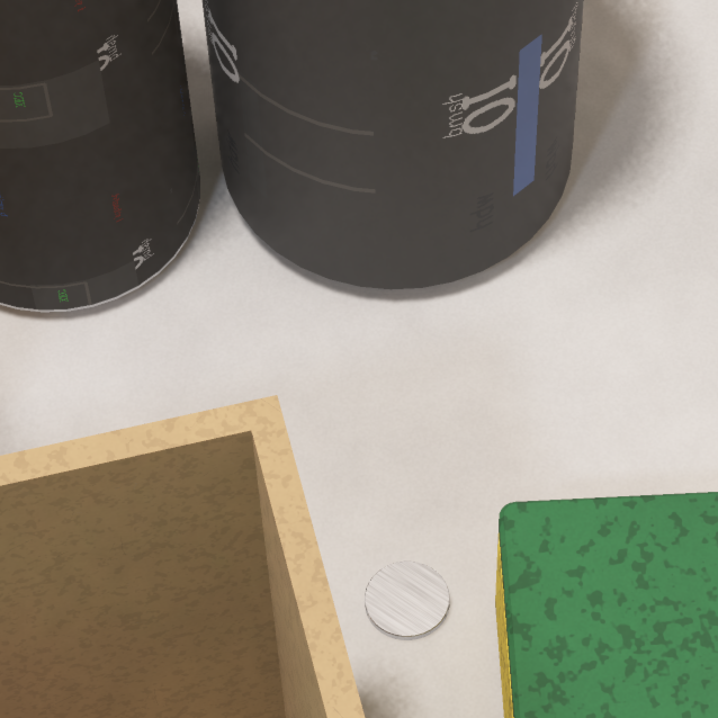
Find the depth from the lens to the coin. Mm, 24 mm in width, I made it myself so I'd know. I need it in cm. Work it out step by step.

Real size ≈ 2.4 cm (from the question)
Opposite edges: (365, 600), (449, 600)
Apparent size = 449 - 365 = 84 px
Focal length ≈ 2560 px
Distance from the camera = focal length × real size / apparent size = 2560 × 2.4 / 84 = 73.1 cm
